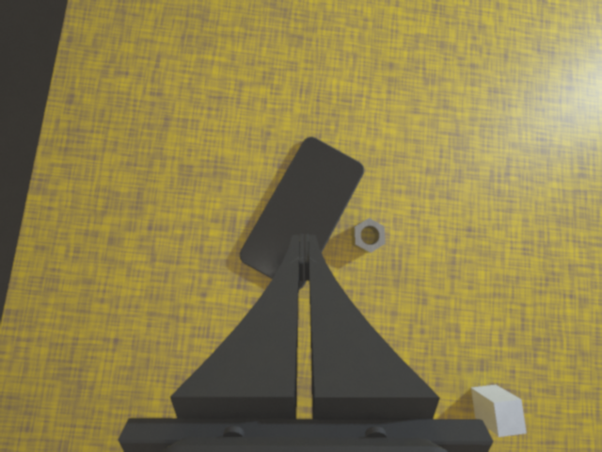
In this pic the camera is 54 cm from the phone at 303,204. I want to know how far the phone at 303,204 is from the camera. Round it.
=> 54 cm.
